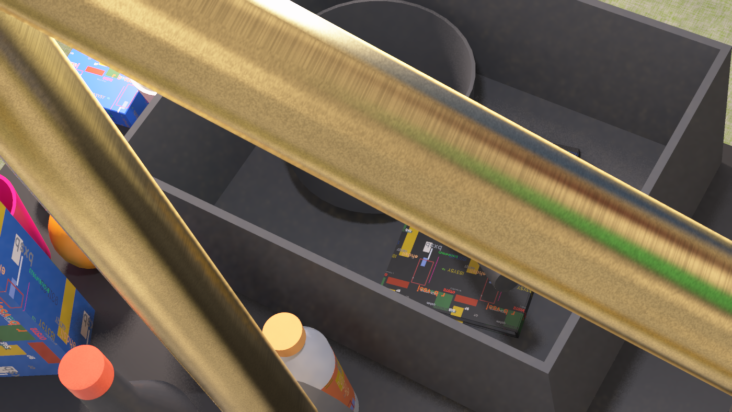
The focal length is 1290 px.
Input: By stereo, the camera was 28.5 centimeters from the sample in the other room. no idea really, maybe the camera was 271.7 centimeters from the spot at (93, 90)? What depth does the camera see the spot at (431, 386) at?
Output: ~106.7 centimeters
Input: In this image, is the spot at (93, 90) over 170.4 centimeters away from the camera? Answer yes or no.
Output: no
